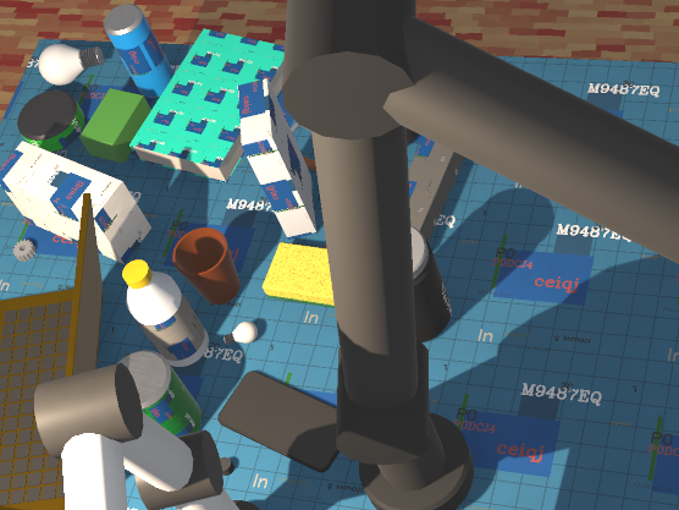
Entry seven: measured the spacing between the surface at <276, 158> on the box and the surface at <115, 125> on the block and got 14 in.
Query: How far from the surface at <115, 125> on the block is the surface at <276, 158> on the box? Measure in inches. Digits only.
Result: 14
